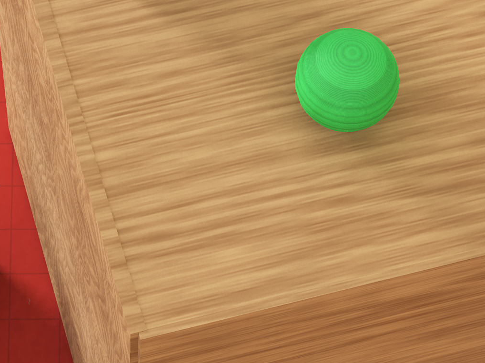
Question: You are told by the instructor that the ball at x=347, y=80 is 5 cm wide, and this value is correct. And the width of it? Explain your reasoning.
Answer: True size = 5.0 cm (your figure)
So the width is 5.0 cm.
